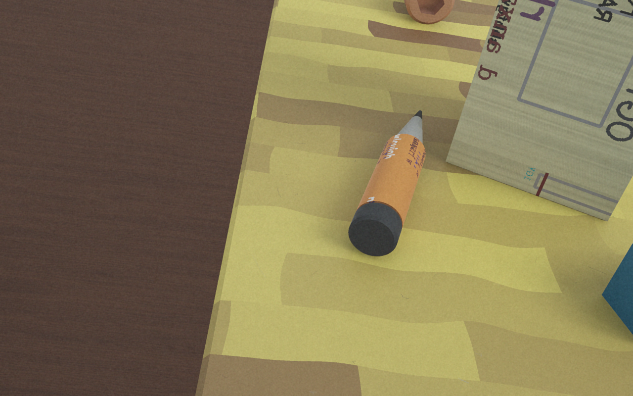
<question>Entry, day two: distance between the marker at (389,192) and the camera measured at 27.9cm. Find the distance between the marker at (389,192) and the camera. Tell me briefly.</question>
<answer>That's 27.9cm.</answer>
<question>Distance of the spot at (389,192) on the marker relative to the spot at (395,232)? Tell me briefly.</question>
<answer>2.2cm</answer>
